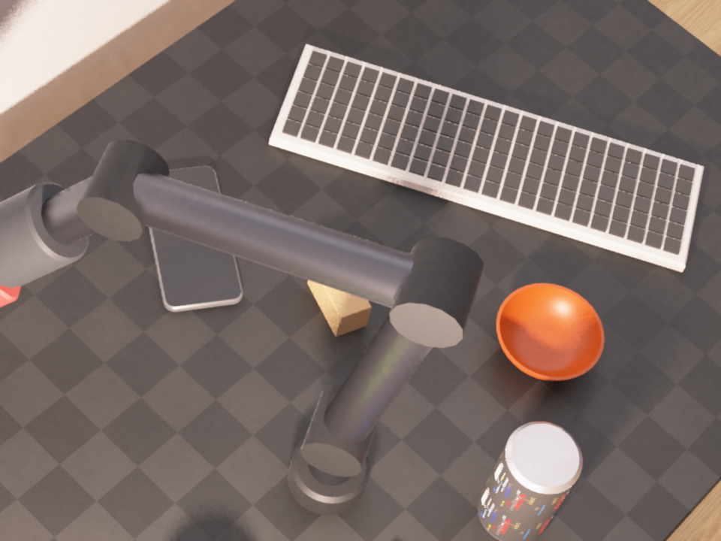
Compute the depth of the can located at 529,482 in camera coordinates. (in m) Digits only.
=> 1.3
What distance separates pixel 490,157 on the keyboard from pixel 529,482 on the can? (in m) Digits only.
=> 0.42
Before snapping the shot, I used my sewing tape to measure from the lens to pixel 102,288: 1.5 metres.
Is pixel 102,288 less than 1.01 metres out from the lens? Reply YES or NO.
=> NO
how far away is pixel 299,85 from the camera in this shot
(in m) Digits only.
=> 1.64
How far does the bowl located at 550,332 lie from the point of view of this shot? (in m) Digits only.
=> 1.54
